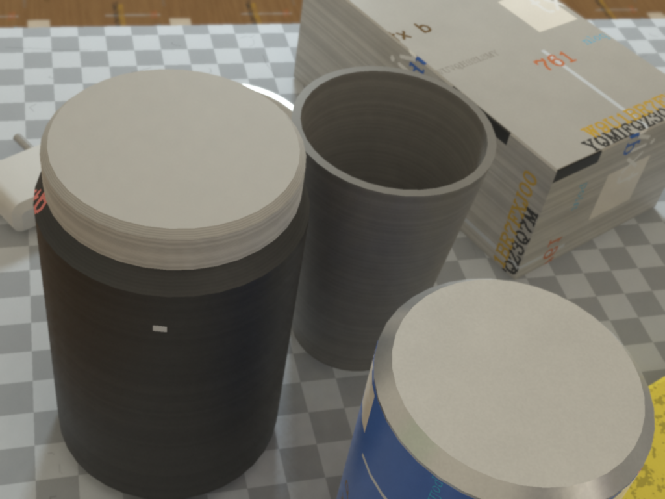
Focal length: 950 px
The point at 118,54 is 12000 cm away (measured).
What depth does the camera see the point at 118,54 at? That 12000 cm doesn't fit this picture. I'd estimate 50.7 cm.
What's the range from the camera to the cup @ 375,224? Close to 31 cm.
